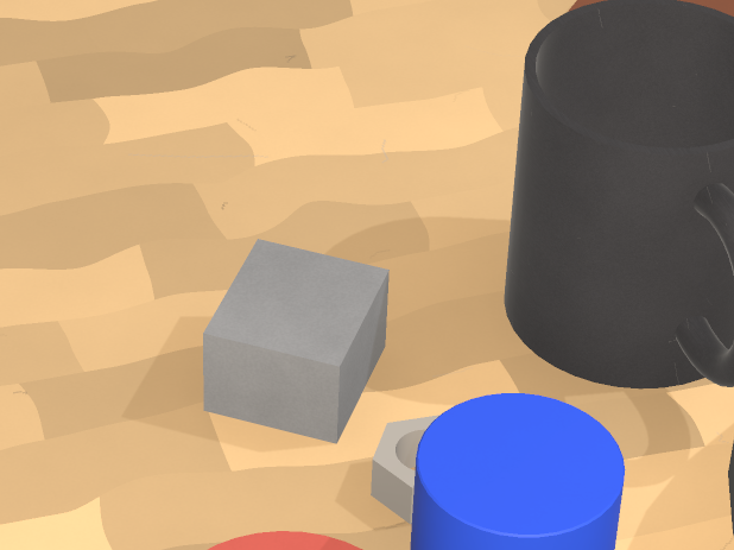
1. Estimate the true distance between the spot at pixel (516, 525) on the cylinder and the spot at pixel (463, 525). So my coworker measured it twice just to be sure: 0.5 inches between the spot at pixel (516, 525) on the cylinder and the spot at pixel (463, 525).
0.5 inches
